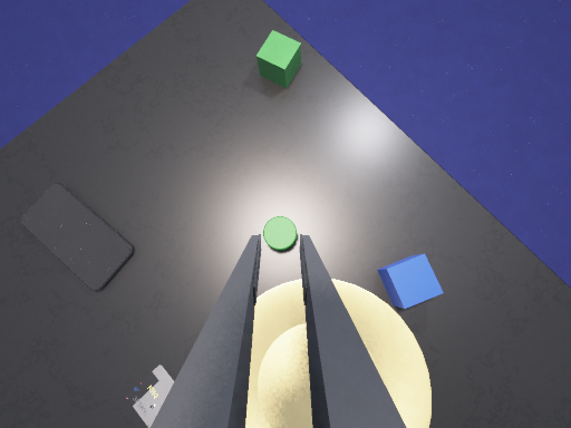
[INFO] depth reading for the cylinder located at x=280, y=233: 38.8 centimeters
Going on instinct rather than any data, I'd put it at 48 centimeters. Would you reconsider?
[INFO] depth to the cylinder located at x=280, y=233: 38.8 centimeters
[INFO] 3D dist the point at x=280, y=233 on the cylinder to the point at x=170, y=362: 20.4 centimeters
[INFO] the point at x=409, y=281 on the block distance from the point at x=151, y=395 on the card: 32.7 centimeters
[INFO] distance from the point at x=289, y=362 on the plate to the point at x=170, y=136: 33.1 centimeters
